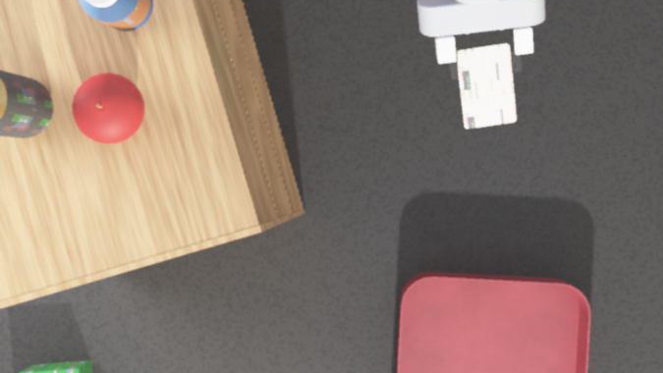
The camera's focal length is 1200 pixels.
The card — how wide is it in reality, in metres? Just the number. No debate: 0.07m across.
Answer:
0.07
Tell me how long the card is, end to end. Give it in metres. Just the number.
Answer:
0.11
